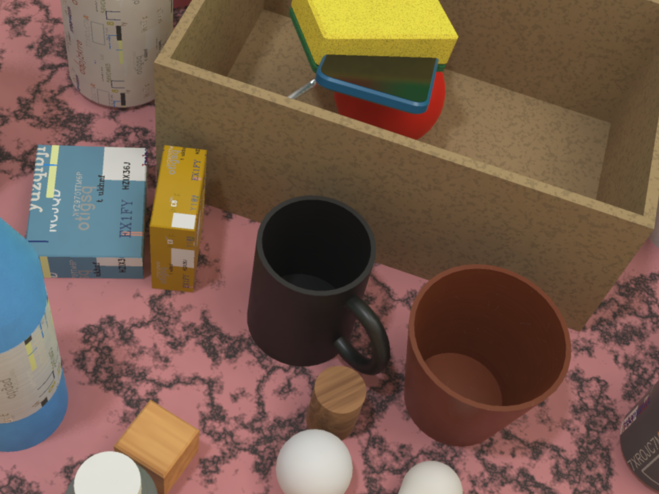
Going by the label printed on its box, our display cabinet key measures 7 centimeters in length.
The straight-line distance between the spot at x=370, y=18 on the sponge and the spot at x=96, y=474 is 32 centimeters.
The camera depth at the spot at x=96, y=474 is 45 centimeters.
